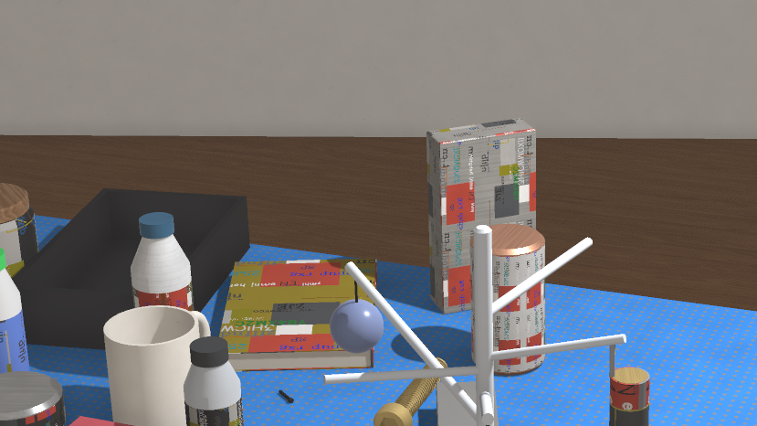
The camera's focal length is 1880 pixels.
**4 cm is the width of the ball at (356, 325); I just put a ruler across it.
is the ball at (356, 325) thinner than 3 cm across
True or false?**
False.

